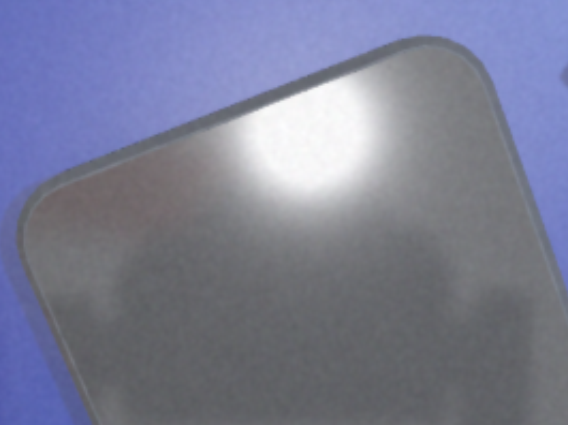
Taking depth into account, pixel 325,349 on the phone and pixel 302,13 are 52 mm apart.
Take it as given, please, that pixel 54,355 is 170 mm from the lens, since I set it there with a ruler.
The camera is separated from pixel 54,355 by 170 mm.
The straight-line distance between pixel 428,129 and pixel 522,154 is 19 mm.
